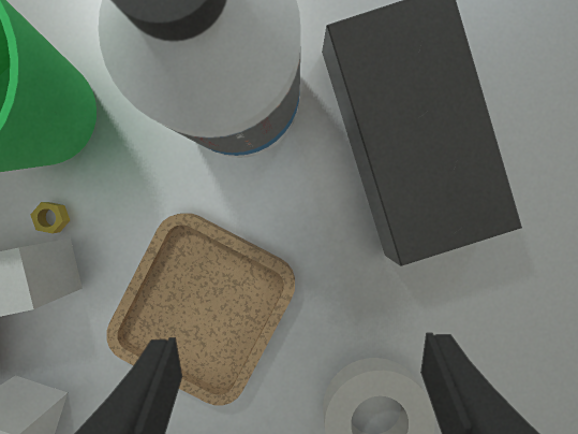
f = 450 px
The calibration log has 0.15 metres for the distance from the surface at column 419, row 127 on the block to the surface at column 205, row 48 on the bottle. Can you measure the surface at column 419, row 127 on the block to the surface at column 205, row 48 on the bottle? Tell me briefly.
Straight line: 0.15 metres.

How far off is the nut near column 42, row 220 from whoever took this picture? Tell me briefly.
0.315 metres.

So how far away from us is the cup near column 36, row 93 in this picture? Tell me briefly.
0.223 metres from the camera.

